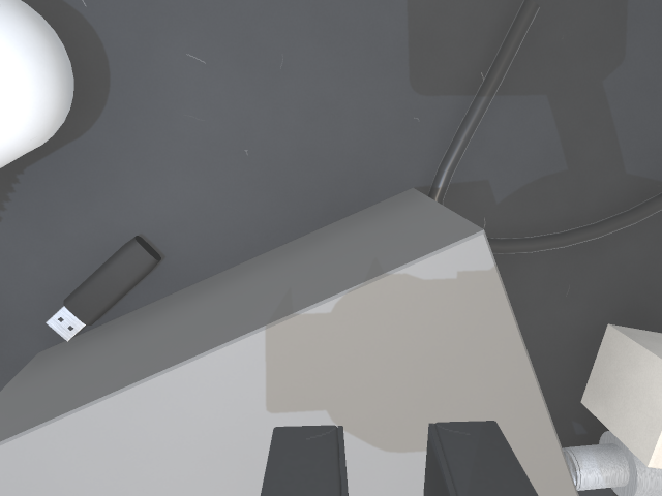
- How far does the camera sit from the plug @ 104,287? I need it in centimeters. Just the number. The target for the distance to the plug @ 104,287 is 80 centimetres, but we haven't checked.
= 22.3
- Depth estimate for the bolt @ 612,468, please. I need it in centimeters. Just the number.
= 25.1
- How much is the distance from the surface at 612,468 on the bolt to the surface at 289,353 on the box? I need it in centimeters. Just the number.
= 18.7
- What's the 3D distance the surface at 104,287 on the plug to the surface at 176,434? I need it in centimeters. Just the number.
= 8.9
